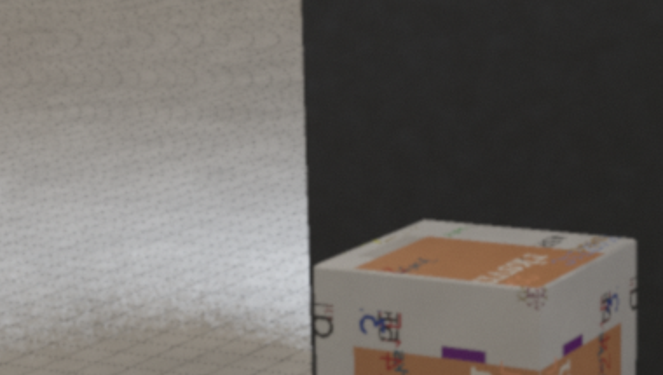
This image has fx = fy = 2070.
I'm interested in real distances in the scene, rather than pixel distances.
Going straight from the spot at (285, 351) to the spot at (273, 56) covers 139.3 cm.
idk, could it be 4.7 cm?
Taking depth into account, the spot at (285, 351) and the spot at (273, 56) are 139.3 cm apart.
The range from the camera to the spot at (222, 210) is 168.7 cm.
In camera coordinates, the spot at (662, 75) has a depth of 72.3 cm.
